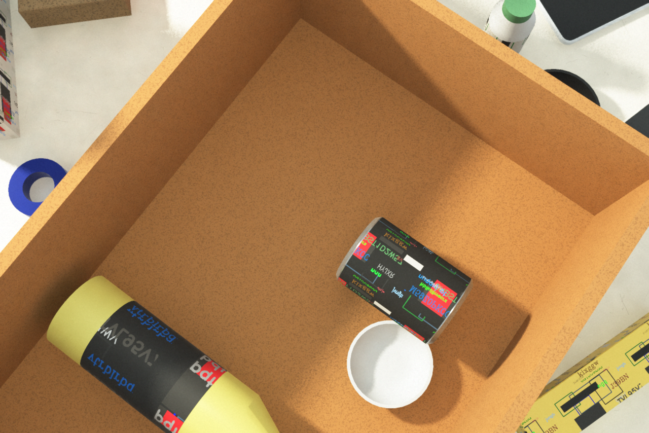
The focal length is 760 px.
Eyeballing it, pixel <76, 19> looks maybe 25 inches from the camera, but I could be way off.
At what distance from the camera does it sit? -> It's roughly 32.4 inches from the lens.
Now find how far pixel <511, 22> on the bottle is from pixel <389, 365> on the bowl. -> Estimated: 14 inches.
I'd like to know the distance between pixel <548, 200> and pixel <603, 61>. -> About 6.7 inches, straight-line.
